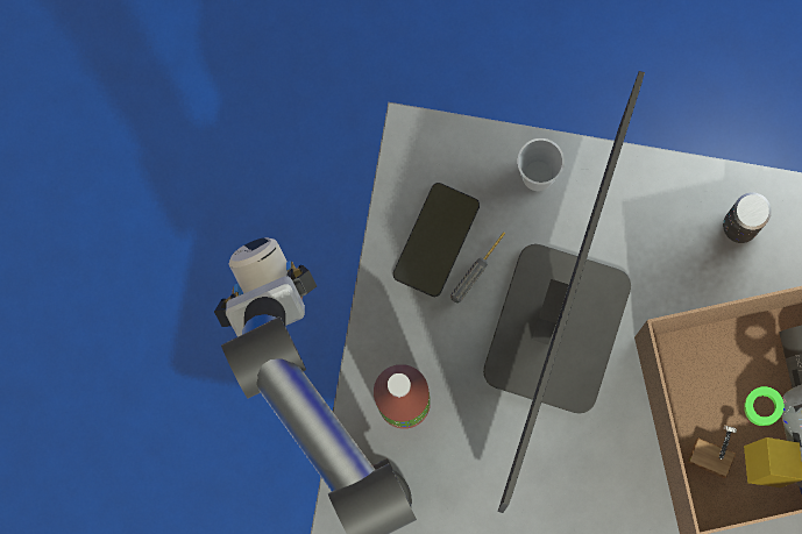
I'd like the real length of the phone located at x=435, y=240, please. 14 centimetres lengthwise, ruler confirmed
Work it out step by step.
True size = 14.0 cm, as given
No estimate is needed, so the answer is 14.0 cm.
